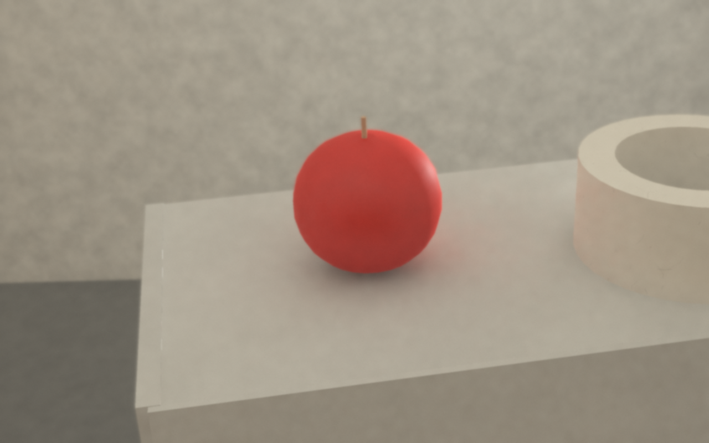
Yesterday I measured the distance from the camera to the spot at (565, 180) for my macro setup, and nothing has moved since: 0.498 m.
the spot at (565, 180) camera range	0.498 m
